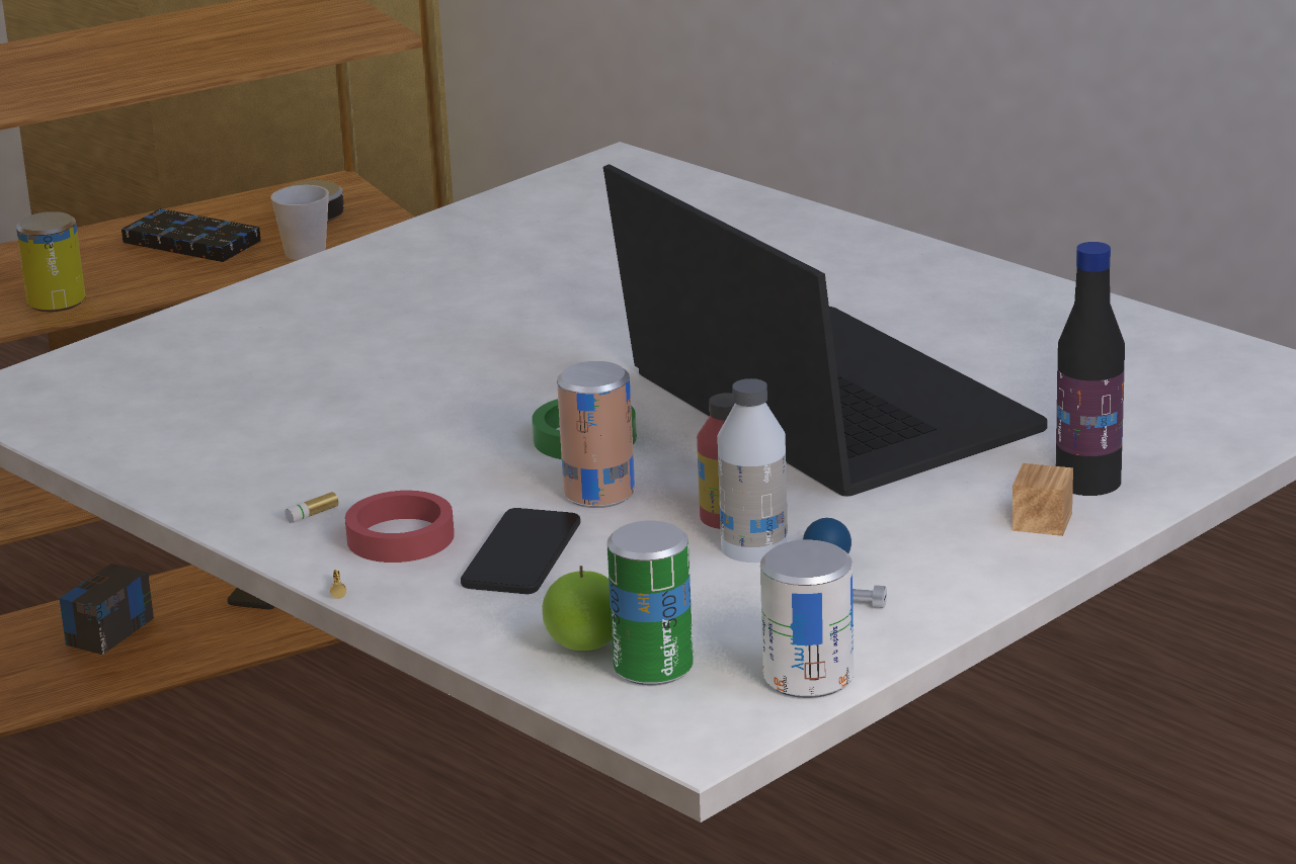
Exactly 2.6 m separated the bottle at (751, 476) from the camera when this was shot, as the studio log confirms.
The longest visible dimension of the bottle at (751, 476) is 0.16 m.
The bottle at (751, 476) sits 2.6 m from the camera.
